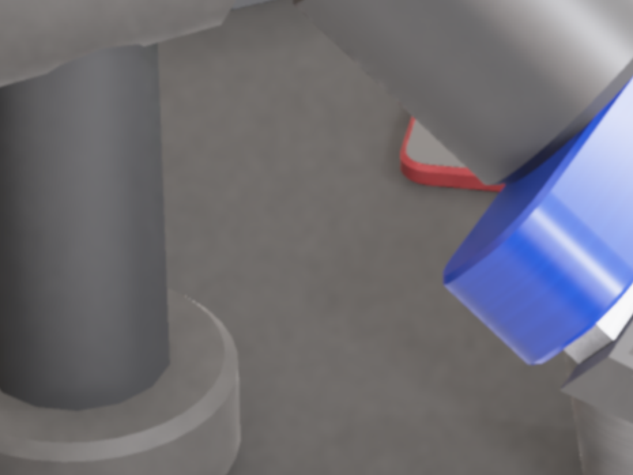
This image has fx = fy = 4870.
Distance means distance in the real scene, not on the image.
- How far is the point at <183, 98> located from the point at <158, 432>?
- 244mm
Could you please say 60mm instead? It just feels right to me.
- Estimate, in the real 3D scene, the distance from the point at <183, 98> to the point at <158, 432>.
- 244mm
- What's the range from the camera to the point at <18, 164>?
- 1415mm
